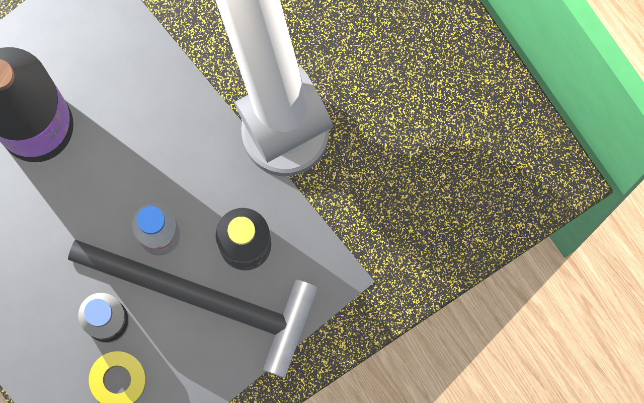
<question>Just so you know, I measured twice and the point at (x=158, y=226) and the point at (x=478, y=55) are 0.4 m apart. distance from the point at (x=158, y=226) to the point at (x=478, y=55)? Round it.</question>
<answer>The 3D distance between the point at (x=158, y=226) and the point at (x=478, y=55) comes to 0.4 m.</answer>
